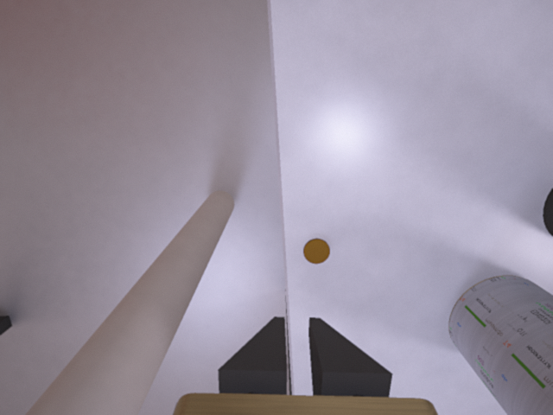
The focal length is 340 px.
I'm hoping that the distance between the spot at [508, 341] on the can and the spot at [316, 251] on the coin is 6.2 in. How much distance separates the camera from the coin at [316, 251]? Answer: approximately 9.5 in
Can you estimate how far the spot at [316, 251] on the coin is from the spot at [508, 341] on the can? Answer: approximately 4.9 in
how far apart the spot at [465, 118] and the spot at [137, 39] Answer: approximately 39.4 in
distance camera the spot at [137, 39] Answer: approximately 38 in
